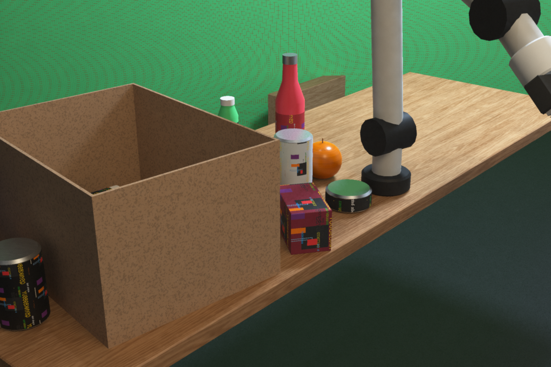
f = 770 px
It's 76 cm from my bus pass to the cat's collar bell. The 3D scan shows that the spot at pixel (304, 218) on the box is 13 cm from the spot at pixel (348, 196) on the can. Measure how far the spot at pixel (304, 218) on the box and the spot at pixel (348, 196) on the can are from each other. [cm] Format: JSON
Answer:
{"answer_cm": 13}
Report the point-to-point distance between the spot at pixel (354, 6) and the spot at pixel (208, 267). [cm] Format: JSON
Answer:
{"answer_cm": 227.6}
